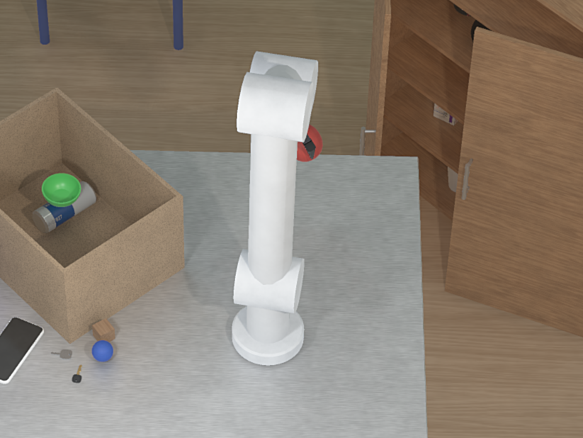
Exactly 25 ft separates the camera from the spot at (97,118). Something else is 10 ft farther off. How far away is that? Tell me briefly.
Going by the figure you gave, it's 35 ft.
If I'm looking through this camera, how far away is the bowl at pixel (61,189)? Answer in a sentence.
The camera sees the bowl at pixel (61,189) at a depth of 19 ft.
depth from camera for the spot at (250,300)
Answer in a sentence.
The spot at (250,300) has a depth from the camera of 17 ft.
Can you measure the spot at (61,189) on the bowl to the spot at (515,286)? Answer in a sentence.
Going straight from the spot at (61,189) on the bowl to the spot at (515,286) covers 6 ft.
